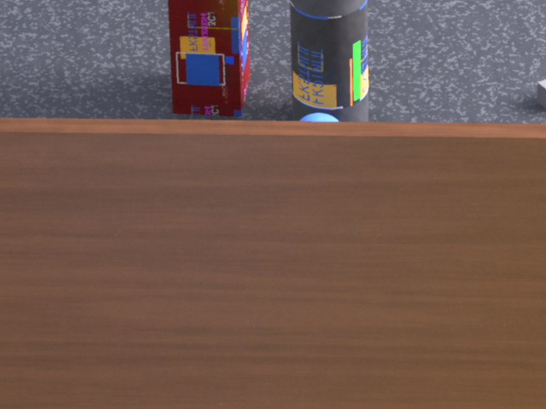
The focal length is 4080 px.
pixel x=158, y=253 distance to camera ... 340cm
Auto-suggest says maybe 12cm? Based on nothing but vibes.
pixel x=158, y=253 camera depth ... 340cm
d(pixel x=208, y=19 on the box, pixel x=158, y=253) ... 67cm
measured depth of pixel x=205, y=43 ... 405cm
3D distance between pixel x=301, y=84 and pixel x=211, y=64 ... 10cm
